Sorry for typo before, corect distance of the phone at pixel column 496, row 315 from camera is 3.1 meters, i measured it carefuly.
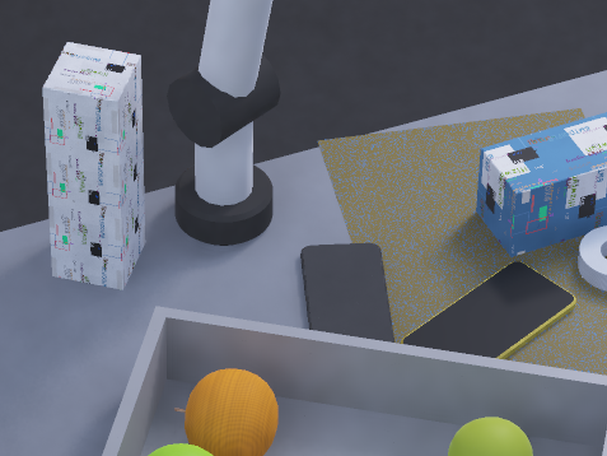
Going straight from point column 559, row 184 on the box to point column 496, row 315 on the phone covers 0.16 meters.
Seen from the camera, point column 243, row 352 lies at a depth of 2.98 meters.
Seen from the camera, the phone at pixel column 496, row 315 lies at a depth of 3.1 meters.
